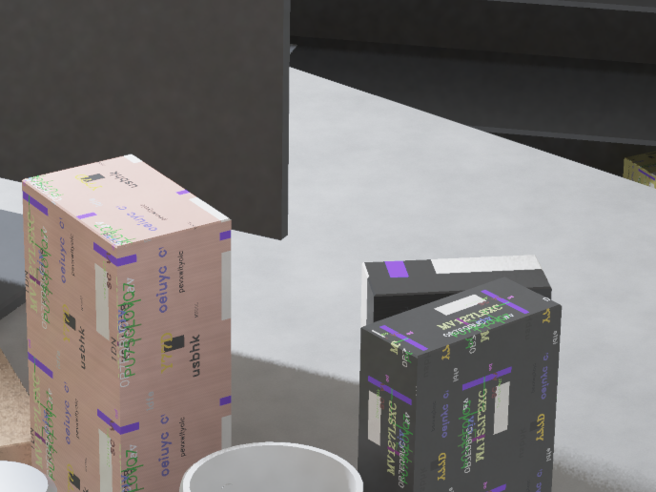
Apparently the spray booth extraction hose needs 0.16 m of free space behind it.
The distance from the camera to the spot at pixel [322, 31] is 3.4 m.
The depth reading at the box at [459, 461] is 1.26 m.
